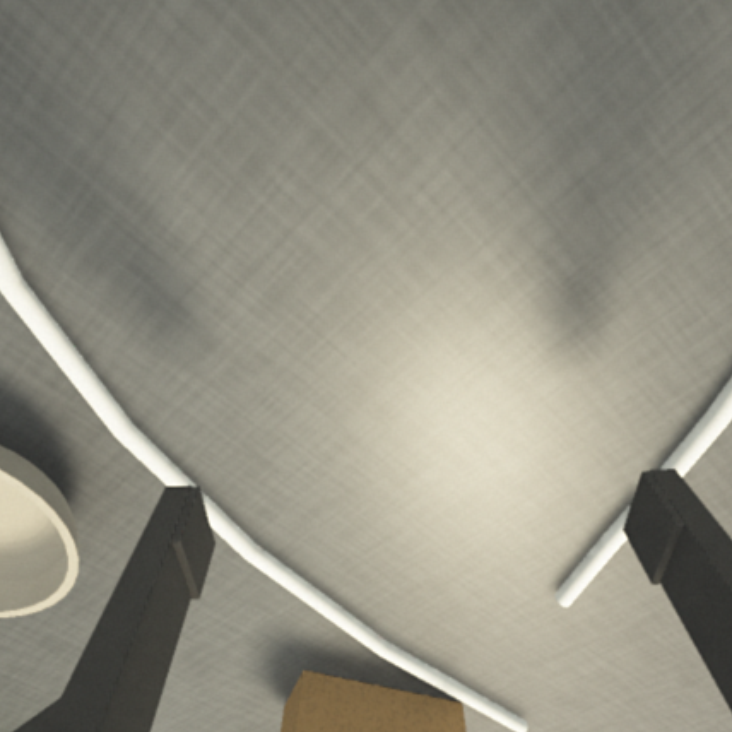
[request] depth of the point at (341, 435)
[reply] Looks like 16.3cm.
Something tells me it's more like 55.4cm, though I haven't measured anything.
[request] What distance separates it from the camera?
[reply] It's 16.3cm away.
